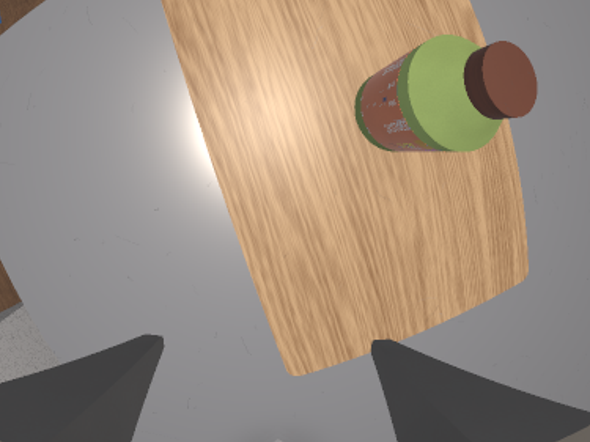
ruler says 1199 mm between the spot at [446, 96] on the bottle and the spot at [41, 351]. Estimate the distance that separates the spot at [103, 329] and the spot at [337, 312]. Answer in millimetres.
177 mm

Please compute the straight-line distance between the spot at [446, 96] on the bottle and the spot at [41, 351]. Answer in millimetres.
1199 mm

